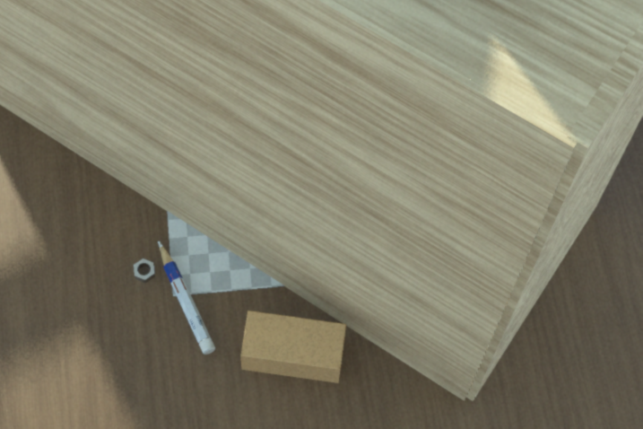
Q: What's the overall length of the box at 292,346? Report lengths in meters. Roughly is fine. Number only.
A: 0.08
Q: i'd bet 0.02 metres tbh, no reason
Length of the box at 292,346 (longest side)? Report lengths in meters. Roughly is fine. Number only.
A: 0.08
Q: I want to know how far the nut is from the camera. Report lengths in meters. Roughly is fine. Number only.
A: 1.18
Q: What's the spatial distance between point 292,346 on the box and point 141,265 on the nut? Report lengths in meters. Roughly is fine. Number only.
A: 0.15
